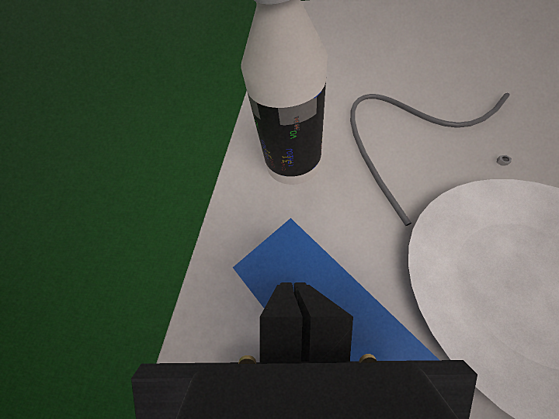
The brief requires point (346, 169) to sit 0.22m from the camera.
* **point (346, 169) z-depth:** 0.255m
